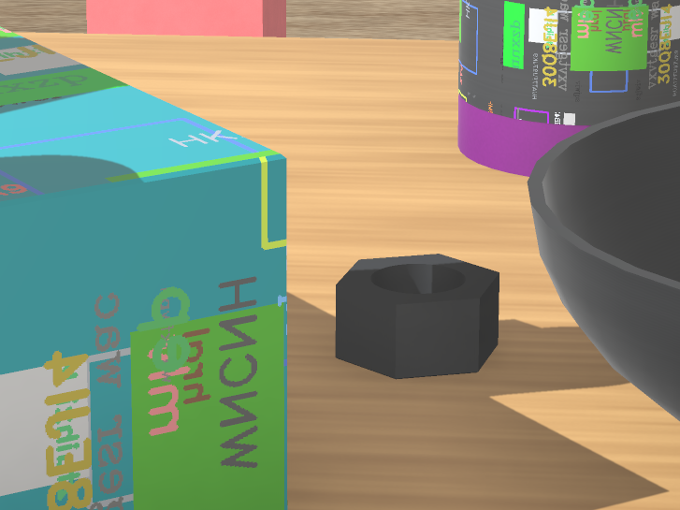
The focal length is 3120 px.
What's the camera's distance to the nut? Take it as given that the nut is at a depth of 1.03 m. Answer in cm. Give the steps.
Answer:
Depth ≈ 103.0 cm (as stated)
So the depth is 103.0 cm.
